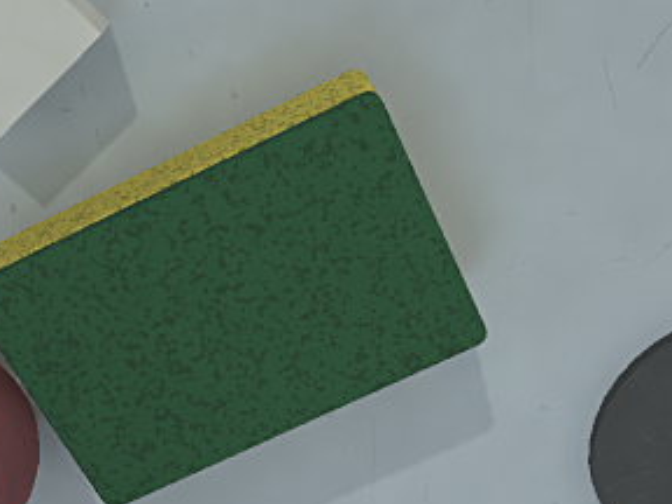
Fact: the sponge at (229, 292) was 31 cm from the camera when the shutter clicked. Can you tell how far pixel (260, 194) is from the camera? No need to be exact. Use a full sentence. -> The camera is separated from pixel (260, 194) by 30 cm.
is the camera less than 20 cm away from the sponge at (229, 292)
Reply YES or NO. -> NO.
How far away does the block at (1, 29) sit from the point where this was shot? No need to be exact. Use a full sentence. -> The camera sees the block at (1, 29) at a depth of 29 cm.
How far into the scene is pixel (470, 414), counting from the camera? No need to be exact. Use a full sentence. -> The distance from the camera to pixel (470, 414) is 38 cm.
